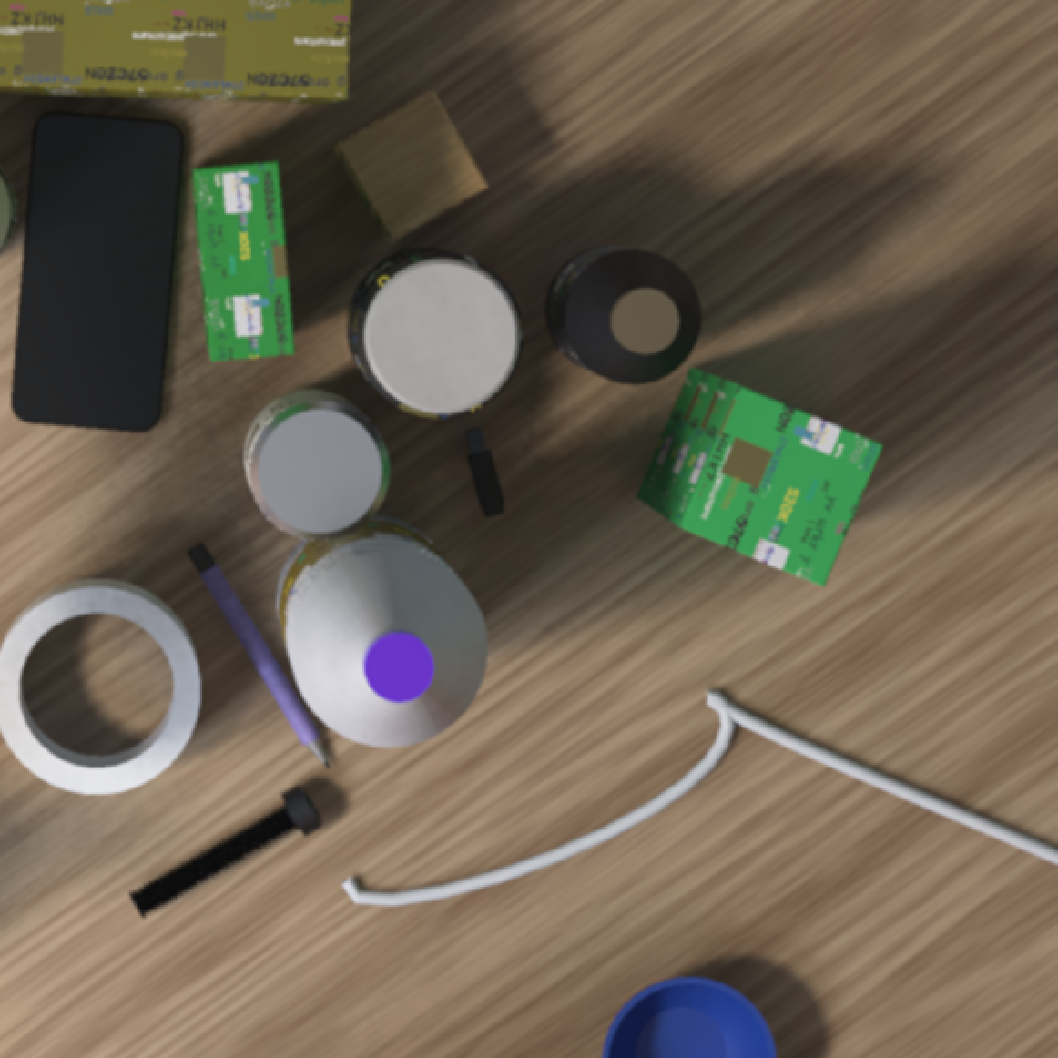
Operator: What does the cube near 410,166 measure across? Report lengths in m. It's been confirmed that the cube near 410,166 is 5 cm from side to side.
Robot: 0.05 m
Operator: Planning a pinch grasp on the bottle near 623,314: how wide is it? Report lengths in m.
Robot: Around 0.06 m
